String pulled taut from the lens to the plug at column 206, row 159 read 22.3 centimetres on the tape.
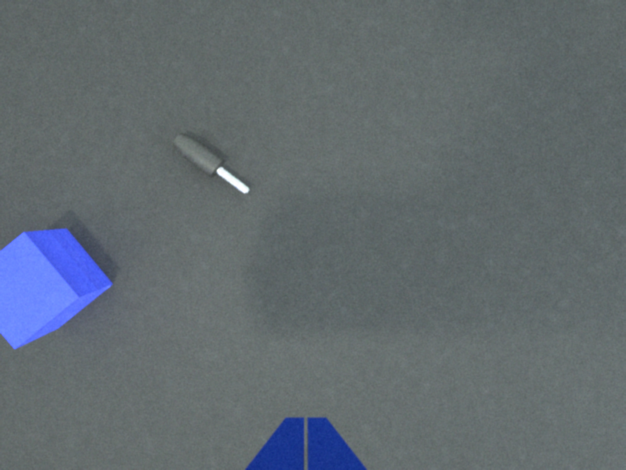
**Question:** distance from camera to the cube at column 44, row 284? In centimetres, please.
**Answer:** 20.1 centimetres

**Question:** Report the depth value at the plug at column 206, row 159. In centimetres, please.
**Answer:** 22.3 centimetres

